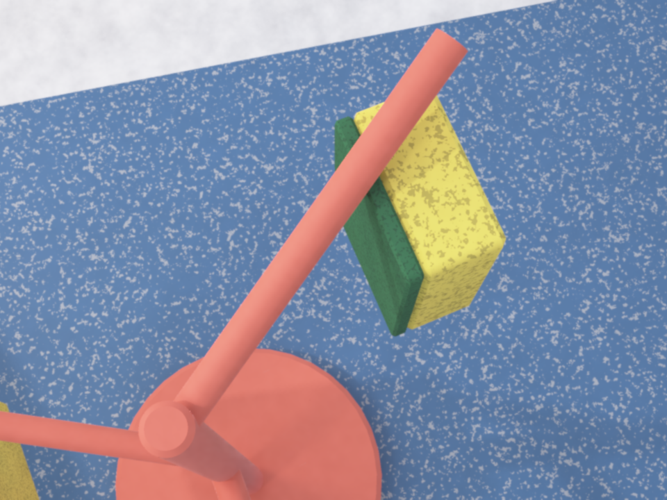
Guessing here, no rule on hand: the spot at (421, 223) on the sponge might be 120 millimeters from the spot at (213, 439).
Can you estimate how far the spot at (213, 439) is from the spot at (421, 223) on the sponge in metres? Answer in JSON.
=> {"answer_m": 0.111}
